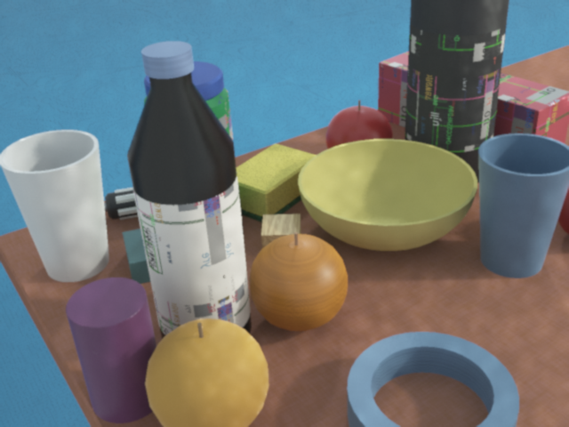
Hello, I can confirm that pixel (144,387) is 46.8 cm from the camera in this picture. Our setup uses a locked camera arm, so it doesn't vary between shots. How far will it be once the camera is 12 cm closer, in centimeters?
34.8 cm

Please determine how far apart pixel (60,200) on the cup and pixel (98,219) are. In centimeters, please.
4.5 cm

